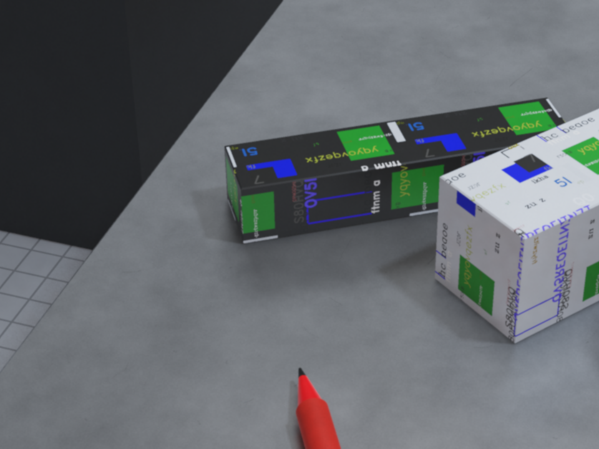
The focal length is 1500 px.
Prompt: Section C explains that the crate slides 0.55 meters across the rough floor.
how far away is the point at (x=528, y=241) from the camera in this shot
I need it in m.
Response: 0.755

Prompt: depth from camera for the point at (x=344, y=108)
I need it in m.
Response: 0.986

